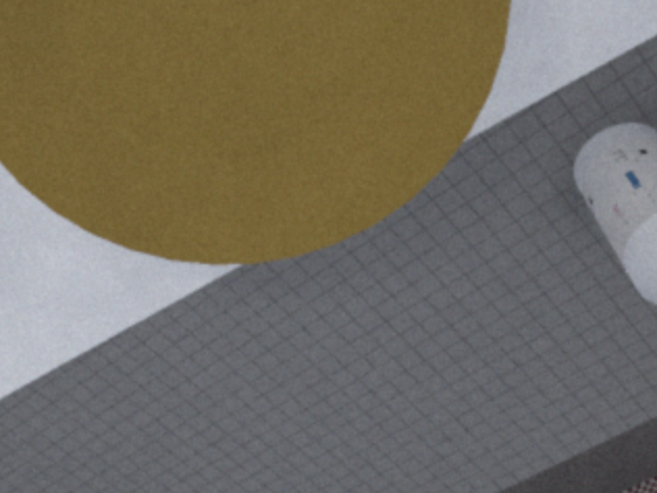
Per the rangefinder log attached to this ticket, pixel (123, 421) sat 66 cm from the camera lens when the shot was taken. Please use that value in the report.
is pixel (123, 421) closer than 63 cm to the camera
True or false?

False

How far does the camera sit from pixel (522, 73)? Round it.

Approximately 52 cm

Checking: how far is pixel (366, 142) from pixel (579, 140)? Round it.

Approximately 13 cm

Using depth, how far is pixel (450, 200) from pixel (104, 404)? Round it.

Approximately 30 cm

